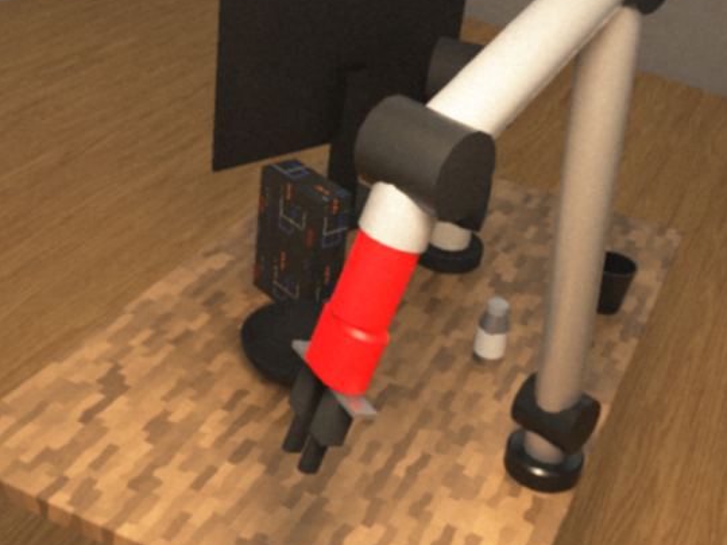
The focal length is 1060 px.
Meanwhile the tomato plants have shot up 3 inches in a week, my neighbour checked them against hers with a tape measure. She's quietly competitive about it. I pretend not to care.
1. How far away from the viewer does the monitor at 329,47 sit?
roughly 69.3 inches
